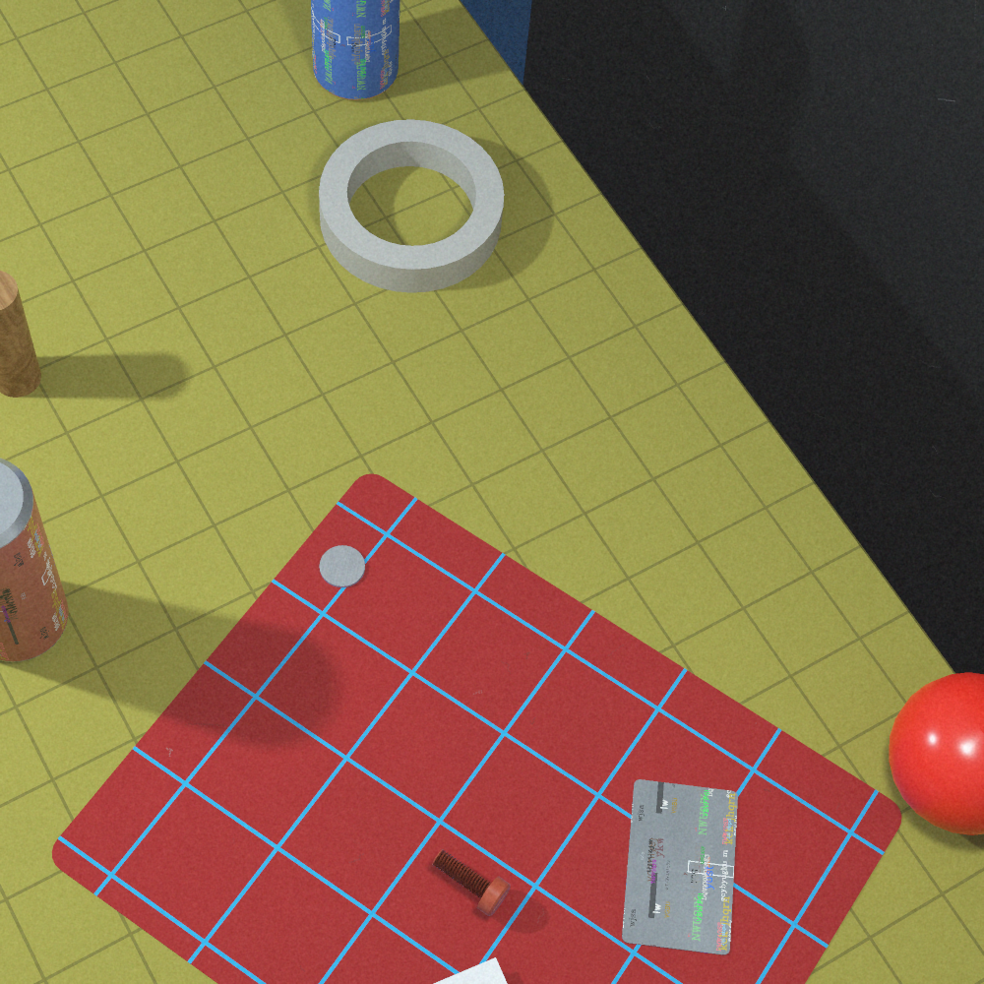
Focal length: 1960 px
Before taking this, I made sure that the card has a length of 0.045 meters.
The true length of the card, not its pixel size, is 0.045 meters.
